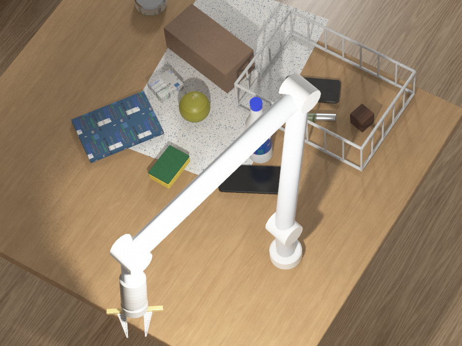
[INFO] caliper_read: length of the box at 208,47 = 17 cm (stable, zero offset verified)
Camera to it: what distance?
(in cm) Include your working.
Real size = 17.0 cm (from the question)
Edge pixels: (173, 19), (241, 72)
Size in the image = √((241 − 173)² + (72 − 19)²) = 86 px
Focal length ≈ 1650 px
Distance from the camera = focal length × real size / size in the image = 1650 × 17.0 / 86 = 326.2 cm
